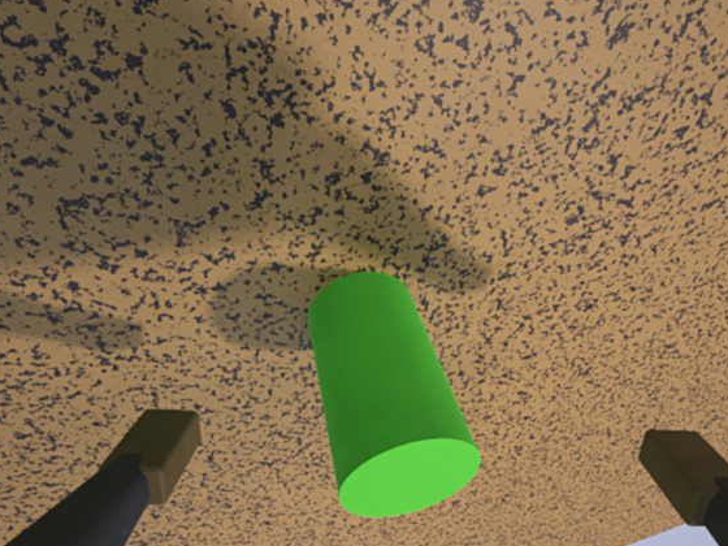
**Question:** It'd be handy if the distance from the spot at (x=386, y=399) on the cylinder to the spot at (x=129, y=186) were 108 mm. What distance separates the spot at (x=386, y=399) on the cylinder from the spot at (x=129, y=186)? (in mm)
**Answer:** Roughly 59 mm.

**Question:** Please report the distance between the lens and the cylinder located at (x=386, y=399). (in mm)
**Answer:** Roughly 82 mm.

